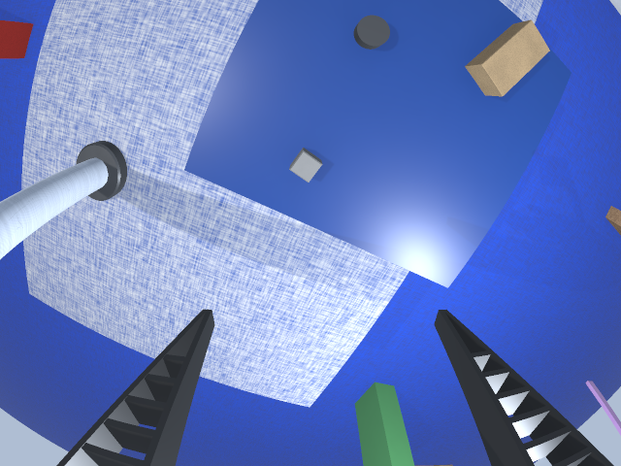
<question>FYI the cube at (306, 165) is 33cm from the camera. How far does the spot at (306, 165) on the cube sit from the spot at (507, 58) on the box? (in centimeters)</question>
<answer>26.8 centimeters.</answer>
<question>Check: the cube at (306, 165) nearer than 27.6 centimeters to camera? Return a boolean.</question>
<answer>False</answer>
